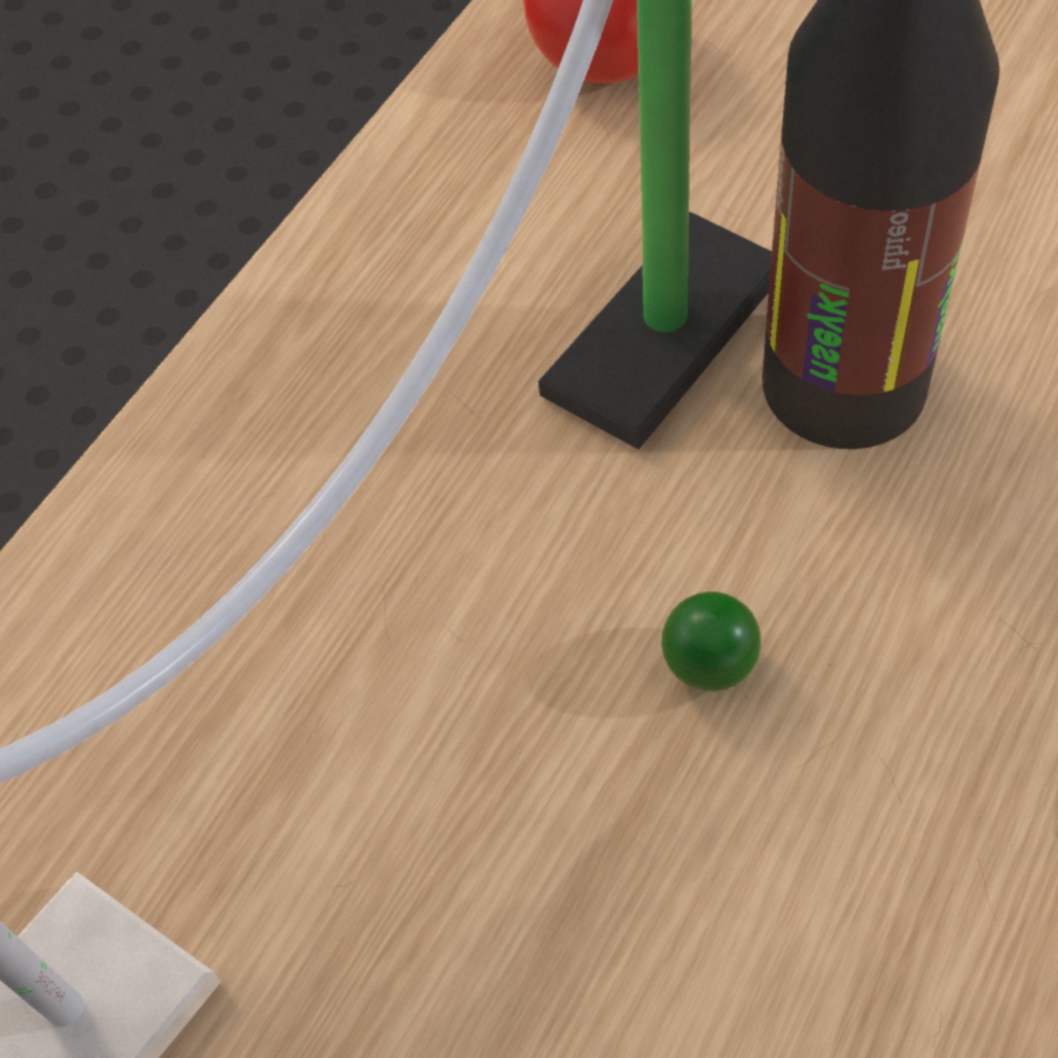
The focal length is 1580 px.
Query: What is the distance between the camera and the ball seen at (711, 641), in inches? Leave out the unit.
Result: 23.9
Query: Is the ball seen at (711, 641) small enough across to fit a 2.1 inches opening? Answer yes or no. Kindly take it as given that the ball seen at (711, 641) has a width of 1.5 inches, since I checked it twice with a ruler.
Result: Yes
